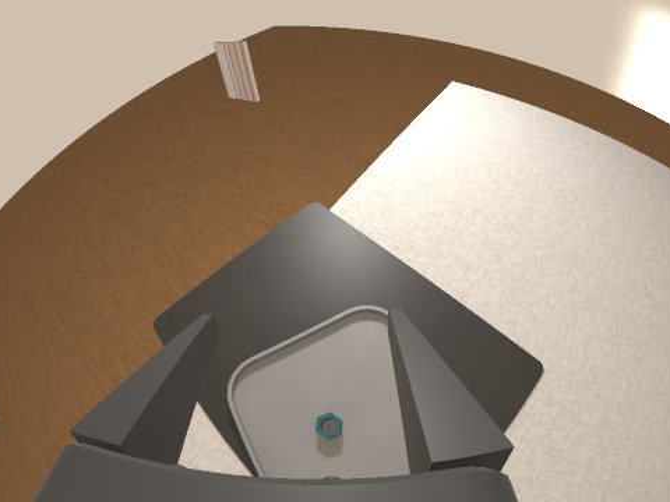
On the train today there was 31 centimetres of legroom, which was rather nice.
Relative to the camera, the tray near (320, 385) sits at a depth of 35.1 centimetres.
